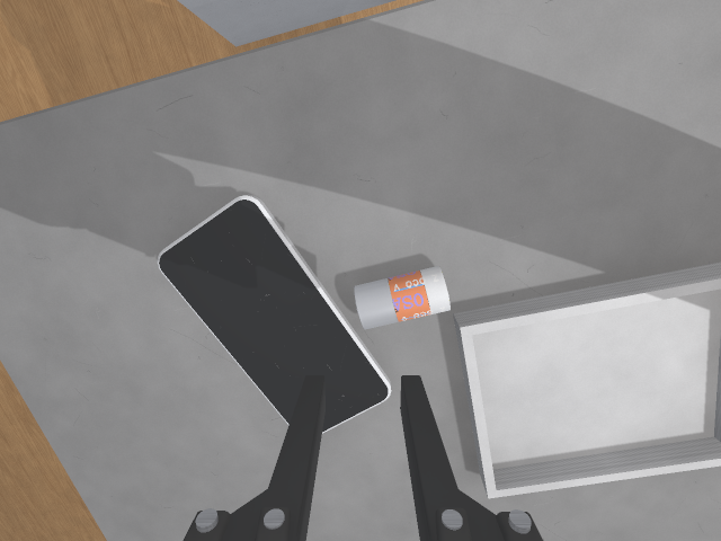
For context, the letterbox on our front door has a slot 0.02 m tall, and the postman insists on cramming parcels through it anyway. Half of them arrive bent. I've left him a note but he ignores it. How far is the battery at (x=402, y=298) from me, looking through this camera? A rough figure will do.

~0.2 m

